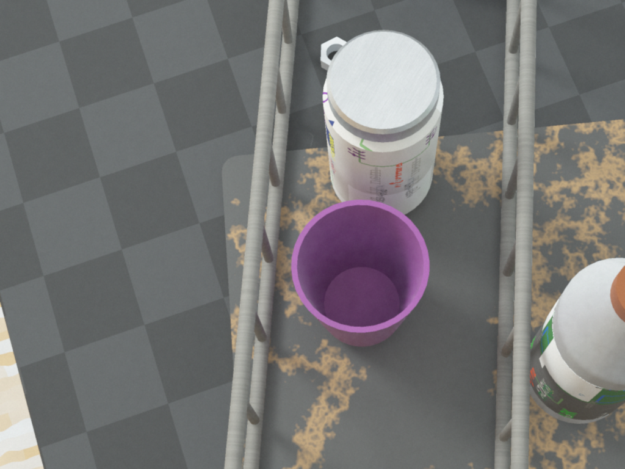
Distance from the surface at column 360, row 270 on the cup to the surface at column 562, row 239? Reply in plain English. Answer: Between the surface at column 360, row 270 on the cup and the surface at column 562, row 239, the distance is 12.4 cm.
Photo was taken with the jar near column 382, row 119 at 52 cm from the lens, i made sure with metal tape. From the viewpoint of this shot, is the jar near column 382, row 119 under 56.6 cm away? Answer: Yes
